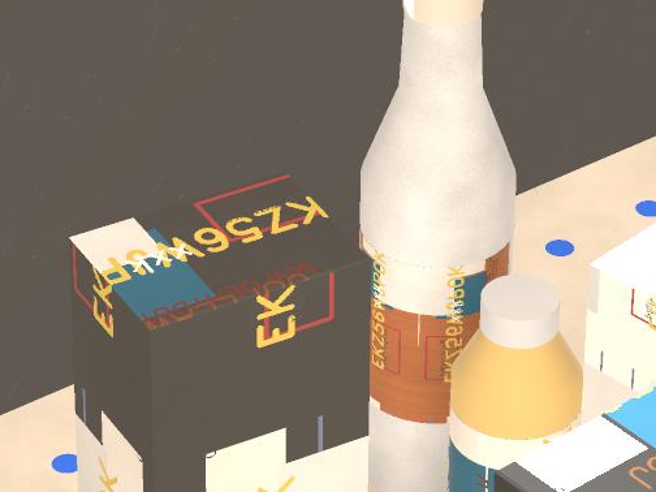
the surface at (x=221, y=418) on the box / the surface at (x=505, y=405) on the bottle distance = 117 mm
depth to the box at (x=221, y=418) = 1482 mm
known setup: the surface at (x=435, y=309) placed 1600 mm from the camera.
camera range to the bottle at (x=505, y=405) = 1566 mm
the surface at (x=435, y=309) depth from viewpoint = 1600 mm
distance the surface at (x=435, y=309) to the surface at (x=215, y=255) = 124 mm
